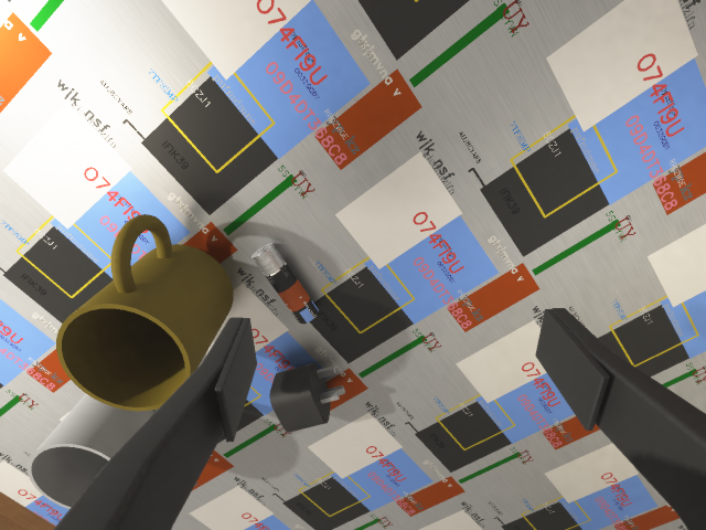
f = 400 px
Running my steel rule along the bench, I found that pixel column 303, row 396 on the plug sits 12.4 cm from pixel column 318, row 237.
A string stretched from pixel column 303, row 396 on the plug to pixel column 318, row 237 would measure 12.4 cm.
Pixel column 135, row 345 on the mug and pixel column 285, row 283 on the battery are 11.9 cm apart.
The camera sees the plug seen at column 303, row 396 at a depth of 31.4 cm.
